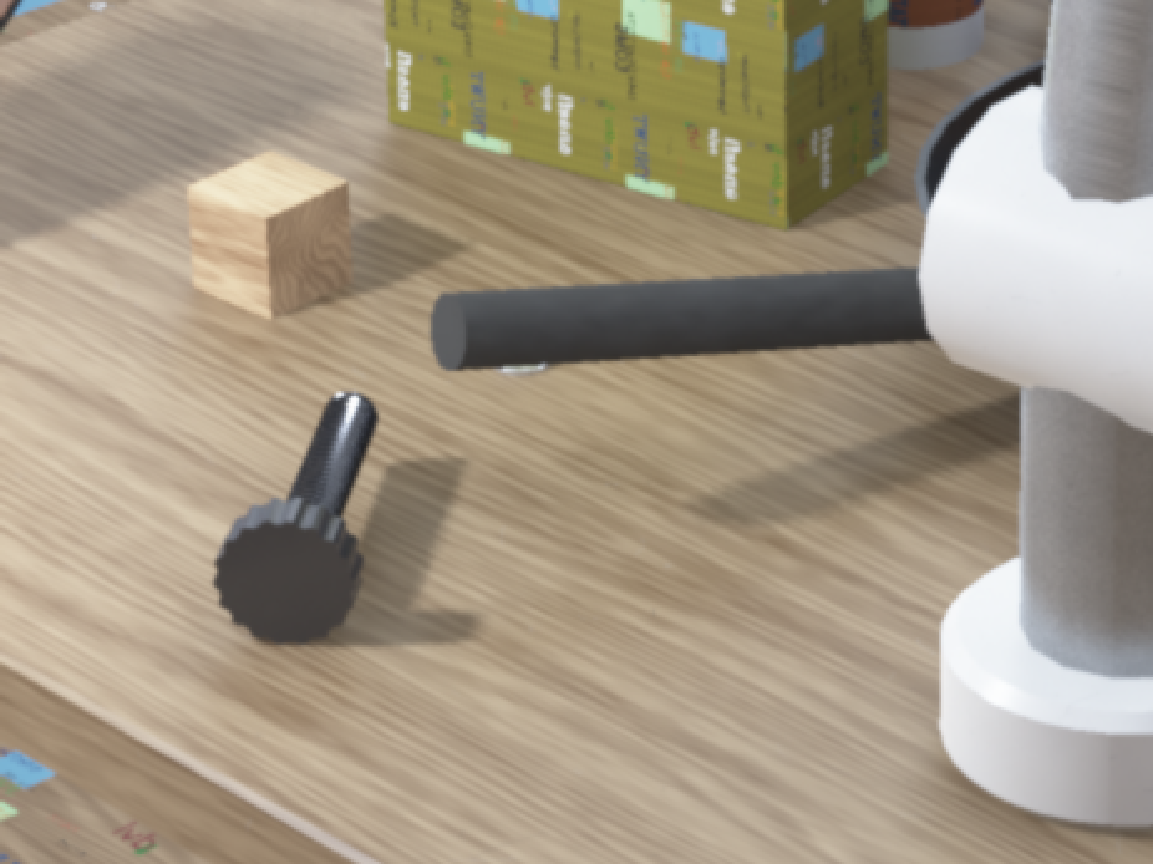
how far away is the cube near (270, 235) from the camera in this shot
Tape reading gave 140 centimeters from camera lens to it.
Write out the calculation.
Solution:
Distance from the camera ≈ 140.0 cm (from the question)
Answer: 140.0 cm
